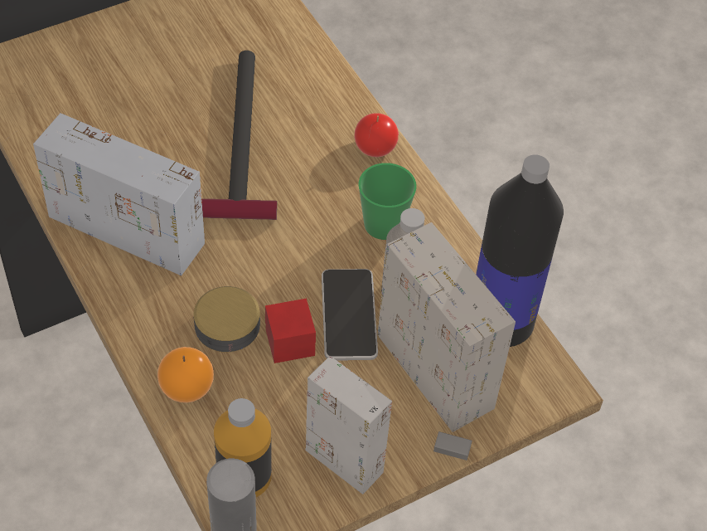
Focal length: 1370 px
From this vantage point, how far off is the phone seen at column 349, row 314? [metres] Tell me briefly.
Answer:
Roughly 1.79 m from the viewpoint.
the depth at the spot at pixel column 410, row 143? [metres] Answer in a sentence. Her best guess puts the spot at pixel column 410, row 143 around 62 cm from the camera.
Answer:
It's about 2.99 m away.
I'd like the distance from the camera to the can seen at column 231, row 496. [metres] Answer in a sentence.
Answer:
It's about 1.49 m away.
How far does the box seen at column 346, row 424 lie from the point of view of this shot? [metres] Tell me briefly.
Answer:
1.55 m.
